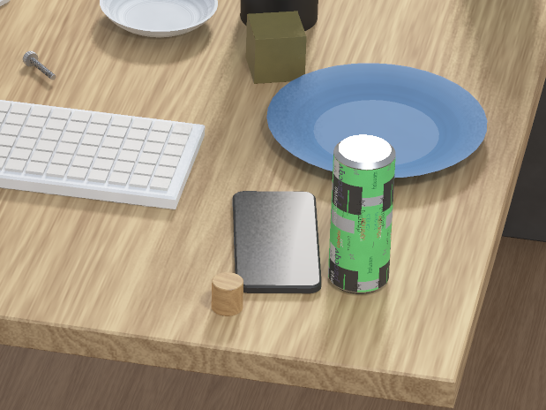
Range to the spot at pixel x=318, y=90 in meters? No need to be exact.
3.3 meters
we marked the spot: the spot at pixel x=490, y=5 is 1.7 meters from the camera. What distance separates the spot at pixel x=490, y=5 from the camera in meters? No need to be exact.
1.7 meters
